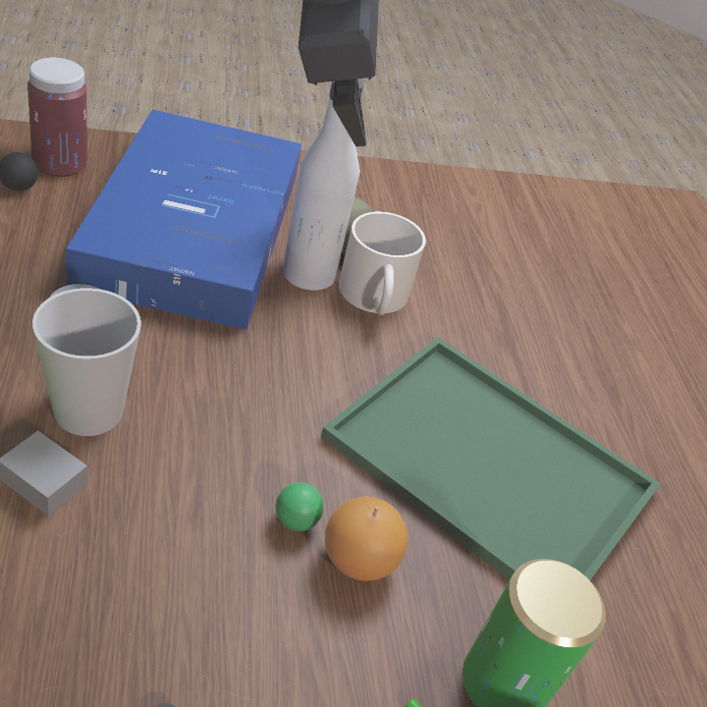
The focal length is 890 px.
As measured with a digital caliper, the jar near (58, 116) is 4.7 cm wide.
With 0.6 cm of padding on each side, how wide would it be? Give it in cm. 5.9
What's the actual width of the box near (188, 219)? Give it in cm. 14.7
